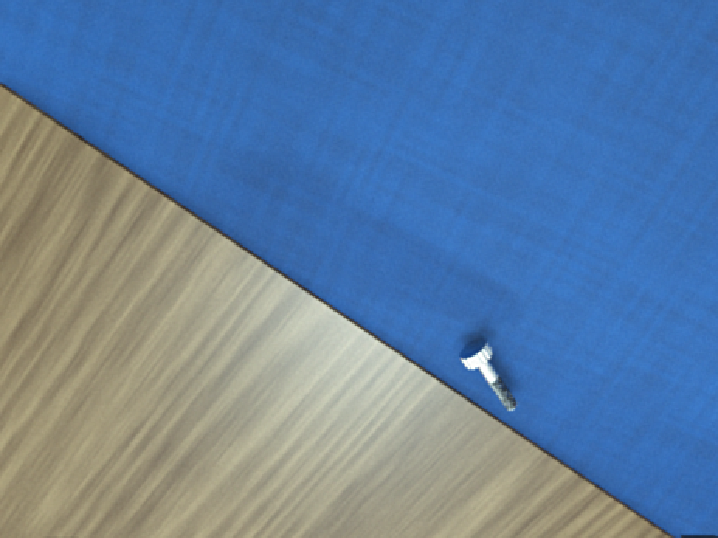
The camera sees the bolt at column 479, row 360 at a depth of 7in.
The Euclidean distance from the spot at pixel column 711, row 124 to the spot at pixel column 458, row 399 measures 3.3in.
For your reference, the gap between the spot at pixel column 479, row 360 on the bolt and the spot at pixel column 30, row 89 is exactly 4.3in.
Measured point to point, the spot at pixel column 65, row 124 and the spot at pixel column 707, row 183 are 5.2in apart.
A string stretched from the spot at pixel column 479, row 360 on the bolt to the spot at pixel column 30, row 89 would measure 4.3in.
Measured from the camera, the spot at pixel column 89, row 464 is 8.3in away.
